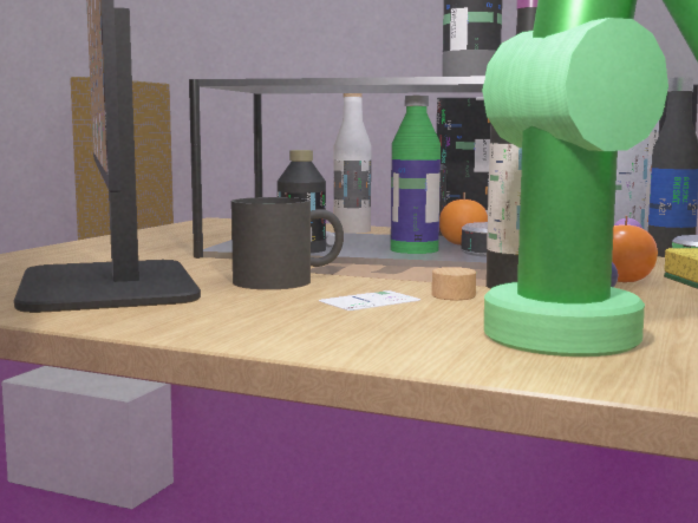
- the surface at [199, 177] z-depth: 104.3 cm
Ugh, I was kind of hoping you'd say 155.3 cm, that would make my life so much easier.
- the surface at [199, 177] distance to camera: 104.3 cm
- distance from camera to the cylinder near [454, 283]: 80 cm
